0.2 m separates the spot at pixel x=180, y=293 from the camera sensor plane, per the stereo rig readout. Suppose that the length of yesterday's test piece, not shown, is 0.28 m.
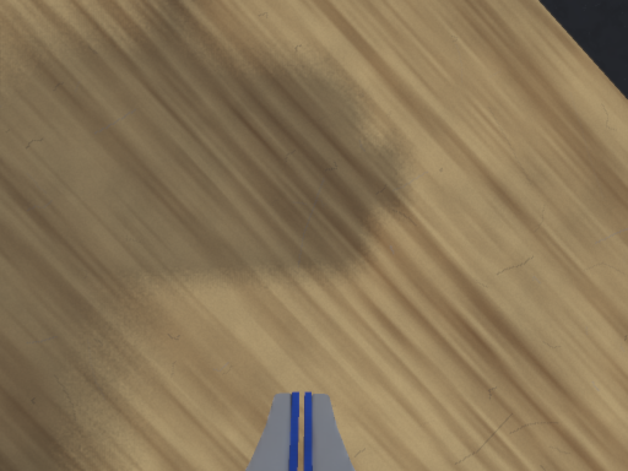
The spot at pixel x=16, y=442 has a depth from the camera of 0.19 m.
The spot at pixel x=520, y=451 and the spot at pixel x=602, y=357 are 0.05 m apart.
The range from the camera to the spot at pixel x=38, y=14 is 0.2 m.
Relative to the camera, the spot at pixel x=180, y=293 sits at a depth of 0.2 m.
